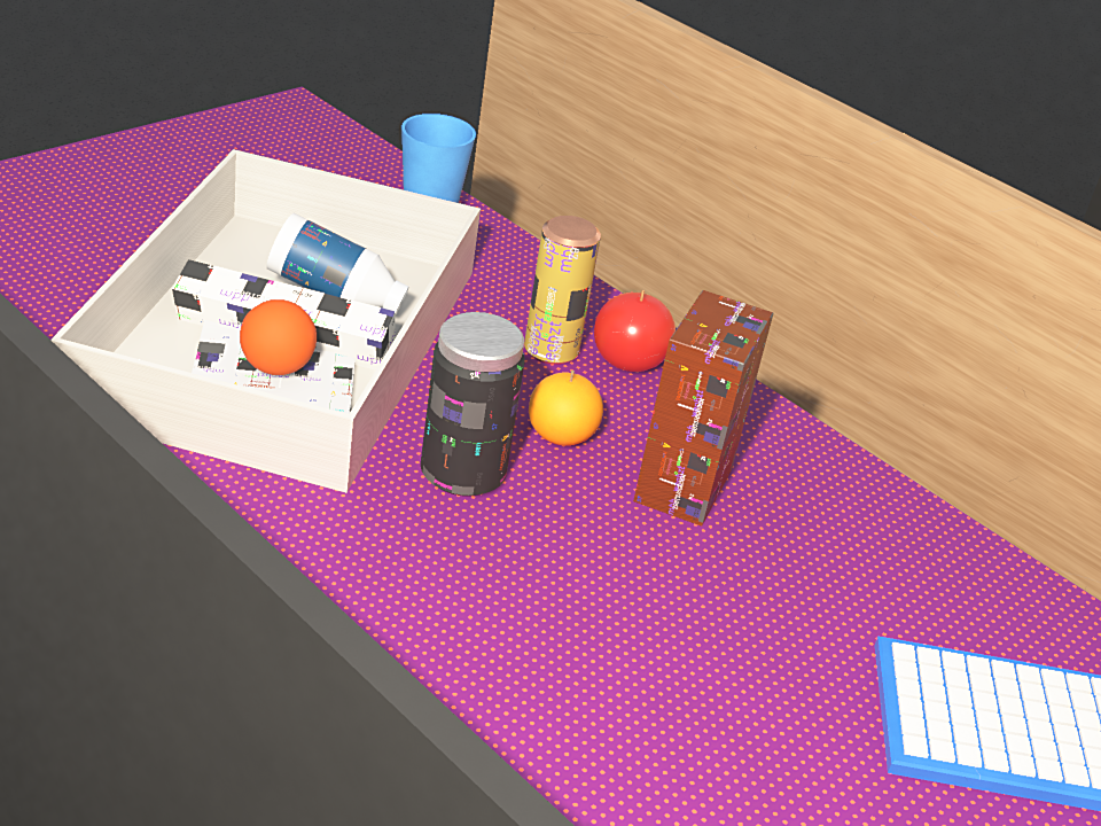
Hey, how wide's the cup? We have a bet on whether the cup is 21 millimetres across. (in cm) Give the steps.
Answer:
Depth: about 159.8 cm
Endpoints: (402, 147), (468, 163)
Span in pixels = sqrt((468 - 402)^2 + (163 - 147)^2) = 68 px
Focal length: about 1570 px
Real span = depth * span in pixels / focal length = 159.8 * 68 / 1570 = 6.9 cm
